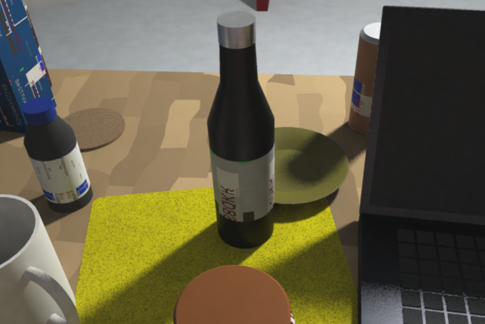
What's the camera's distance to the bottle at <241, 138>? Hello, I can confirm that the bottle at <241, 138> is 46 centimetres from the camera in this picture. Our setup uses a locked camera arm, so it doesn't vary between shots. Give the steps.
Distance from the camera ≈ 46.0 cm (from the question)
Answer: 46.0 cm
